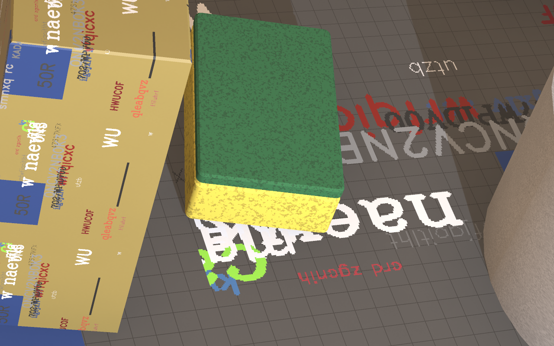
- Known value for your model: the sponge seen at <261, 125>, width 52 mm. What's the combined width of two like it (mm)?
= 104
